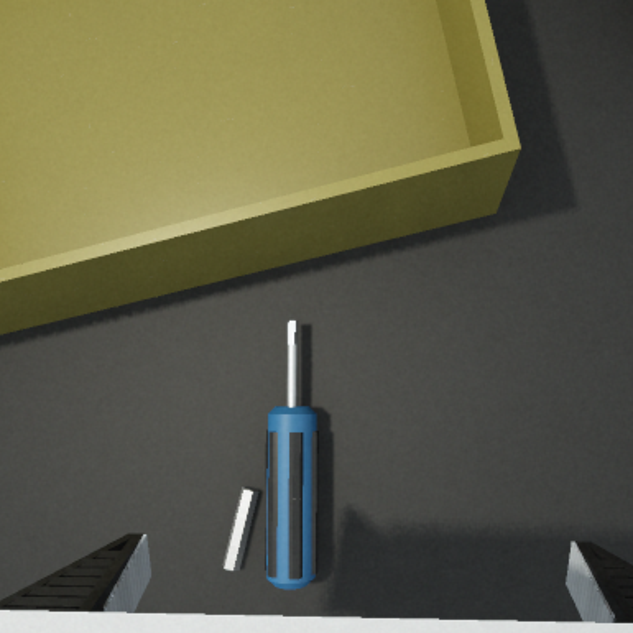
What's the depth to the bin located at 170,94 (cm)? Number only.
29

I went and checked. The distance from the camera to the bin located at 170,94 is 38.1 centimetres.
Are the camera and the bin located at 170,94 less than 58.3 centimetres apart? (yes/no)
yes

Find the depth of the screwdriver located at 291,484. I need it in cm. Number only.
31.7

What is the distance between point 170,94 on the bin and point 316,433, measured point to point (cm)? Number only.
21.9

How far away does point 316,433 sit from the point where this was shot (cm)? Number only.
32.8

